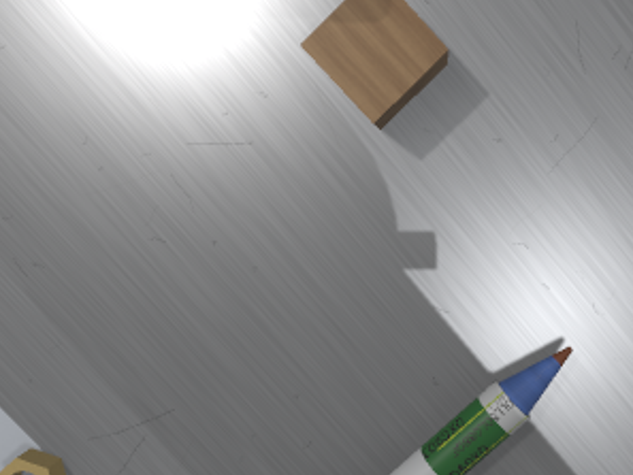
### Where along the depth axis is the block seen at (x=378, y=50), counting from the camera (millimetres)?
approx. 187 millimetres

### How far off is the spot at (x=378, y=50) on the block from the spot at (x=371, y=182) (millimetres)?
approx. 40 millimetres

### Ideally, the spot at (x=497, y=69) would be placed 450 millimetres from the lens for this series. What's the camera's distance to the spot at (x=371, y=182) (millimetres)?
approx. 214 millimetres

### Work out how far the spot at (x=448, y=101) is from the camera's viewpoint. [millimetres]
approx. 209 millimetres

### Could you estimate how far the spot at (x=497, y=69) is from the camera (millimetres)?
approx. 206 millimetres

